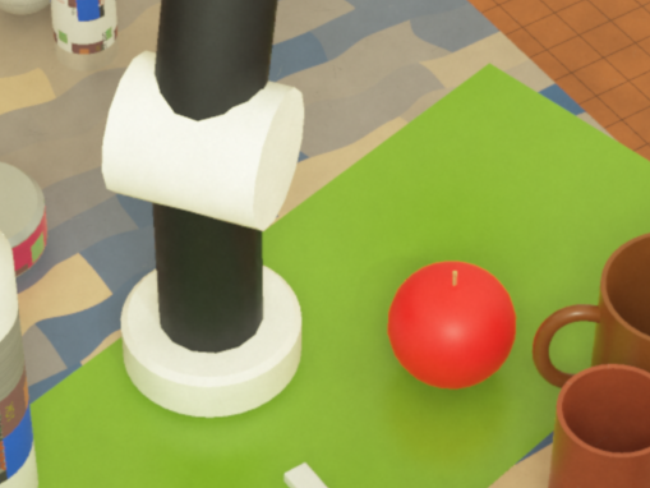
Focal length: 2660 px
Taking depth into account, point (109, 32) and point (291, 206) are 0.18 m apart.
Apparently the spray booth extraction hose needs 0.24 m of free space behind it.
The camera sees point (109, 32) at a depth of 1.77 m.
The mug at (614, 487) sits 1.45 m from the camera.
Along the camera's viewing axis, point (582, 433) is 1.51 m out.
